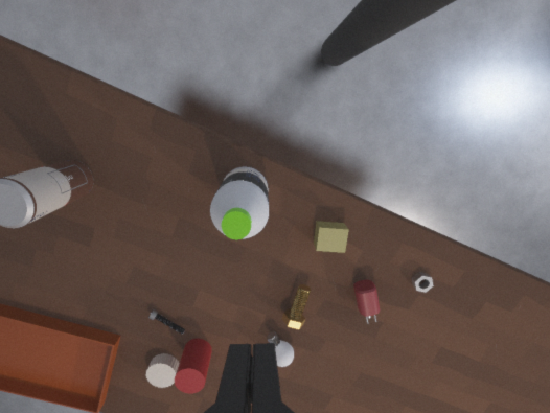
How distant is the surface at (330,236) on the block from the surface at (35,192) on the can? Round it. 36 cm.
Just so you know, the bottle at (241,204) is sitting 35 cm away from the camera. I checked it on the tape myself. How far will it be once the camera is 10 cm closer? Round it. 25 cm.
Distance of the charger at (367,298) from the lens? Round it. 50 cm.
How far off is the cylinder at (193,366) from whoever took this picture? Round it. 49 cm.
